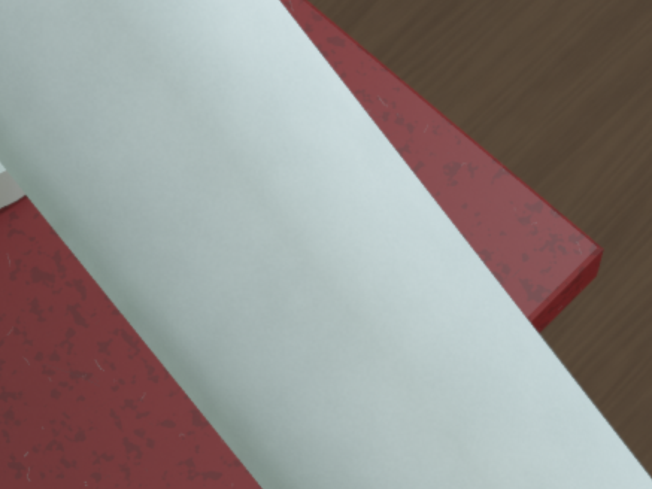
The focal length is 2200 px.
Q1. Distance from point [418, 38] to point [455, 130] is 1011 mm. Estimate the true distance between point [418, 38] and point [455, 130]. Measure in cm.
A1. 101.1

